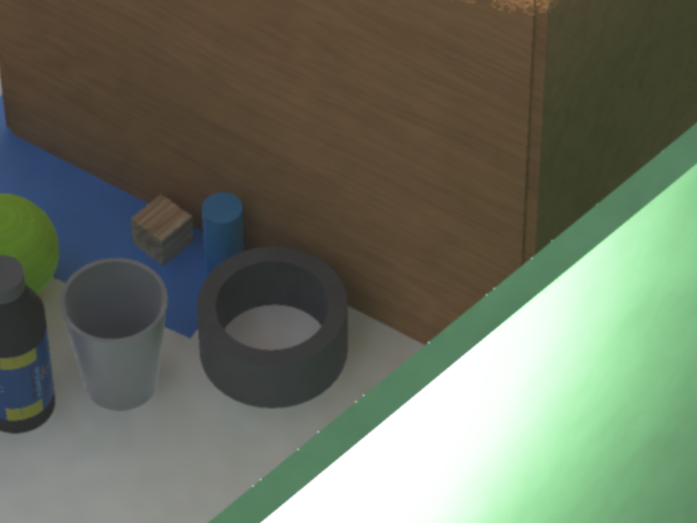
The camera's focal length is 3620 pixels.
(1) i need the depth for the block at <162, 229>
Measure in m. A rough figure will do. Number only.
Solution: 2.5
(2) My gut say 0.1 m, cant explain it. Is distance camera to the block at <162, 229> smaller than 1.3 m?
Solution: nope
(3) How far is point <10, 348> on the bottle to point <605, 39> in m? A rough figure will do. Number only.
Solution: 0.4
